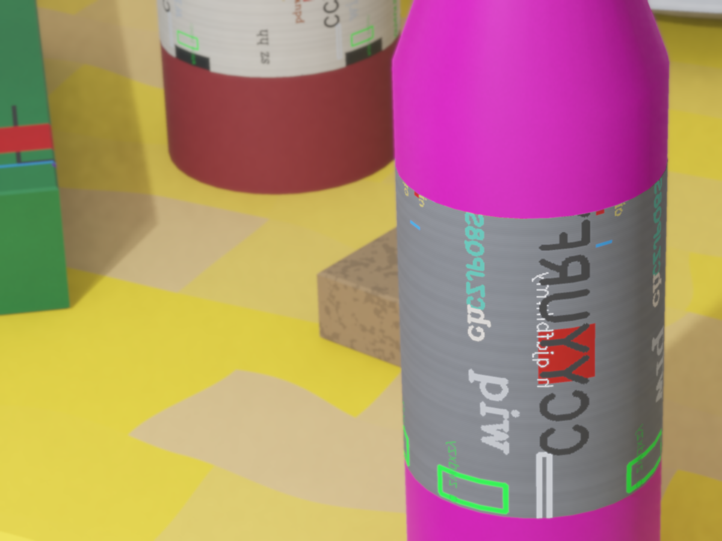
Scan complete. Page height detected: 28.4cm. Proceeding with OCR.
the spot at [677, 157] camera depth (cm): 87
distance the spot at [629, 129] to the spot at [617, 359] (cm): 5.5
